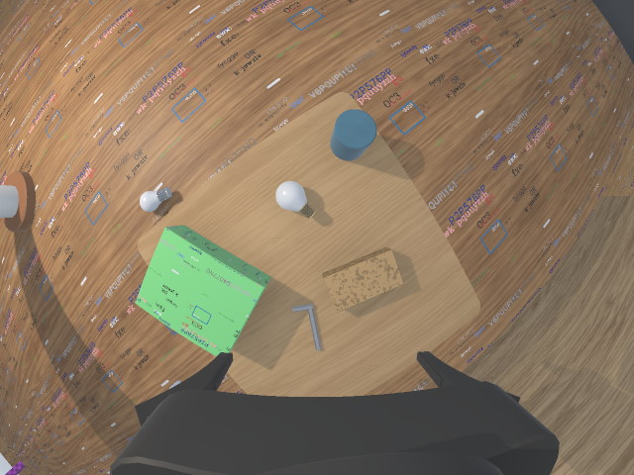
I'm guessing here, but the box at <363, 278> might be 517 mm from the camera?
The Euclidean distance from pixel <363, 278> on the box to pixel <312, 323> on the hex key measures 70 mm.
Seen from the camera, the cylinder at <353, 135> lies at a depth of 215 mm.
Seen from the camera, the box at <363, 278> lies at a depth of 253 mm.
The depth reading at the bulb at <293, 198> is 244 mm.
